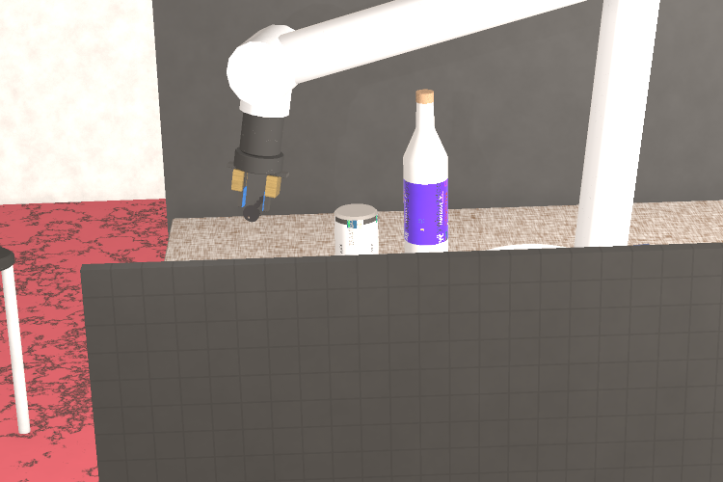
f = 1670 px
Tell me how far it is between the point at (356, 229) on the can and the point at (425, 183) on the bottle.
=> about 0.5 feet
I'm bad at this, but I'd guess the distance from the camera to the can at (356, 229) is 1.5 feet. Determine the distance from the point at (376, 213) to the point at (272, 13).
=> about 1.5 feet
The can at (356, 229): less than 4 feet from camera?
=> no
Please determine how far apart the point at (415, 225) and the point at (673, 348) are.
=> about 2.9 feet
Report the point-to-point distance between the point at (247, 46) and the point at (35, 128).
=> about 10.7 feet
